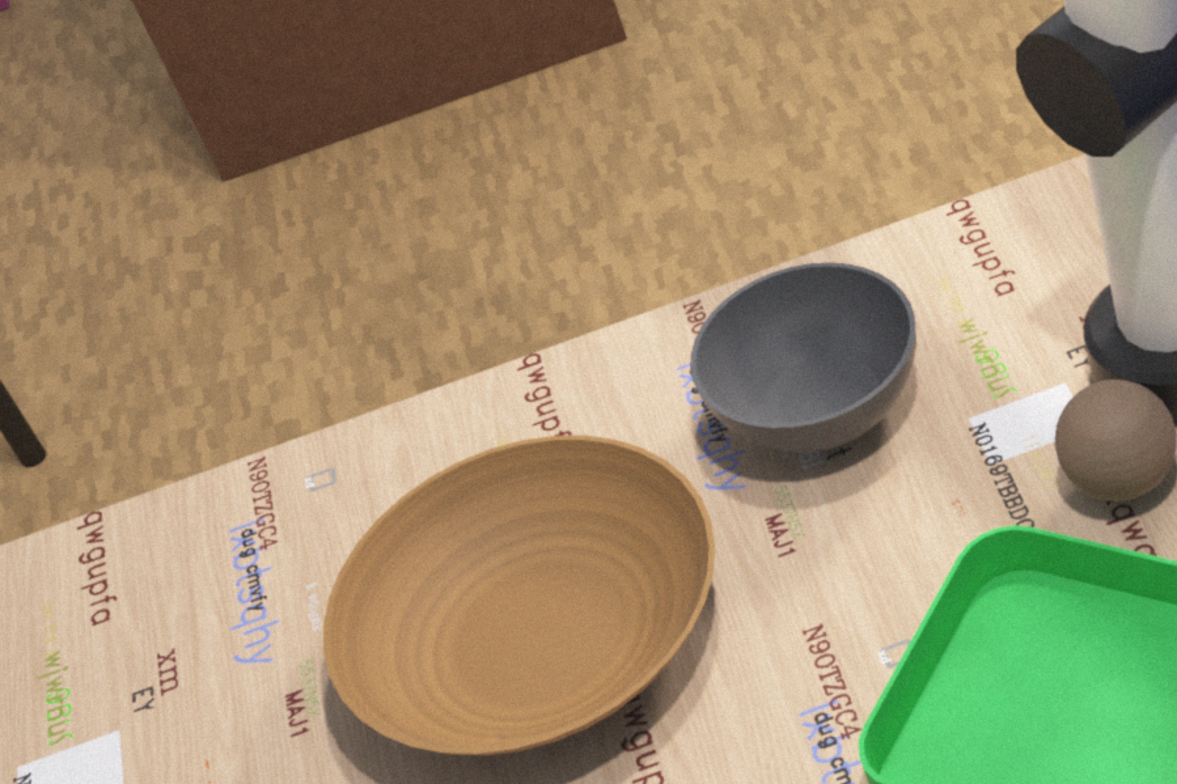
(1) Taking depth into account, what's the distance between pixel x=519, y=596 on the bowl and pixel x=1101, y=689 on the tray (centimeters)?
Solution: 29.6
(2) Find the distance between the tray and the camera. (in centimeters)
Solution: 109.4
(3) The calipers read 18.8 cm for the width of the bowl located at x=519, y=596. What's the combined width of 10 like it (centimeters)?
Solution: 188
